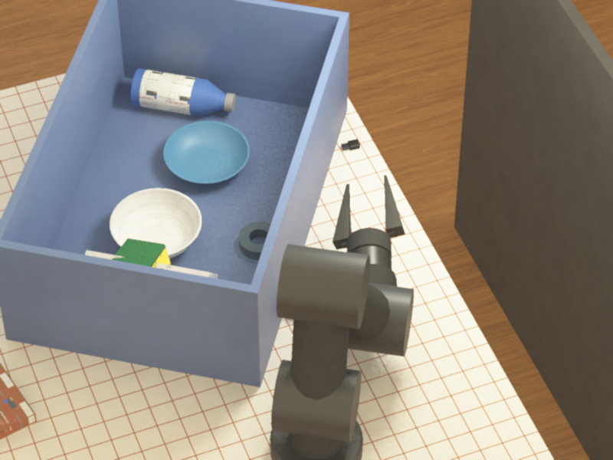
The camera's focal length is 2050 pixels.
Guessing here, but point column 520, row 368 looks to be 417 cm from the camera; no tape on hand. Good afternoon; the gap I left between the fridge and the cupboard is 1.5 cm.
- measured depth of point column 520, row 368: 401 cm
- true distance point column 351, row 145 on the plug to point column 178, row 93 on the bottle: 30 cm
